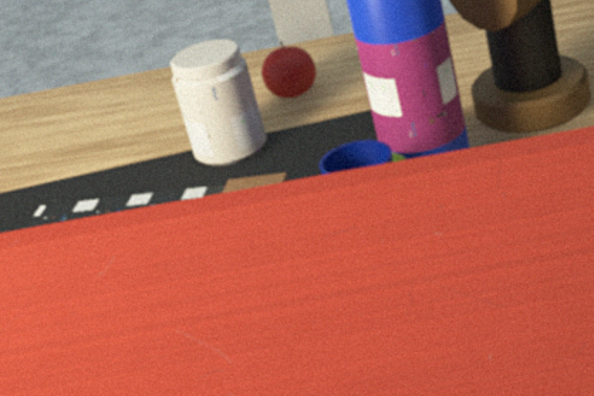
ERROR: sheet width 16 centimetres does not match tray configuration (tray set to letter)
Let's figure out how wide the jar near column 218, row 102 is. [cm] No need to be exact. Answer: 8 centimetres.
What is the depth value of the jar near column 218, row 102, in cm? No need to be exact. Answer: 136 centimetres.
